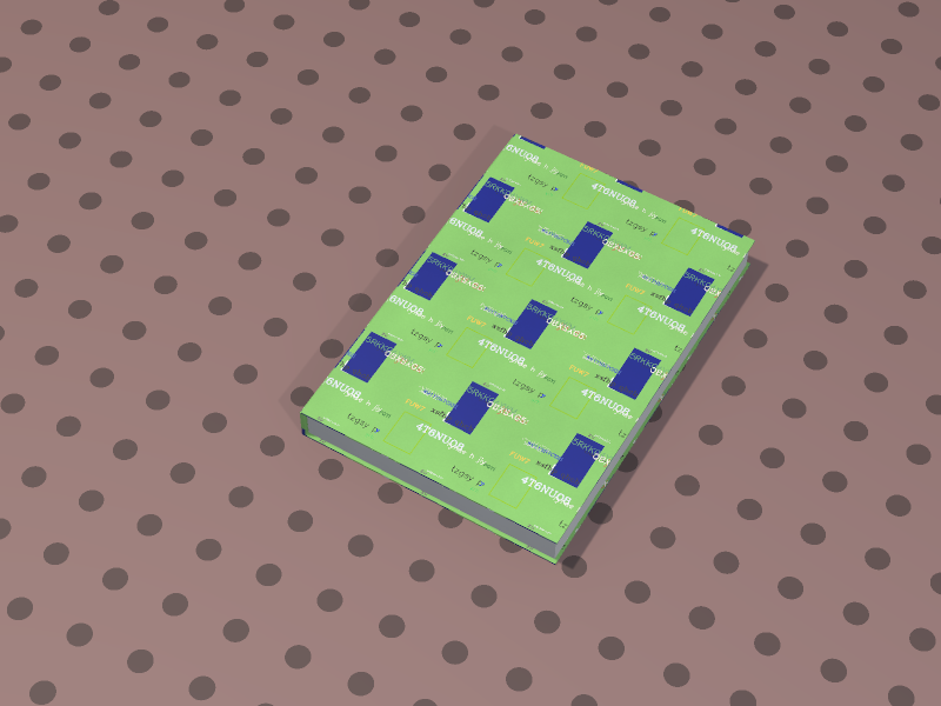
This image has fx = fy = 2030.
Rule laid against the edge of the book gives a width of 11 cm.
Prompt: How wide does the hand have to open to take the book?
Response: For the book, the width is 11 cm.

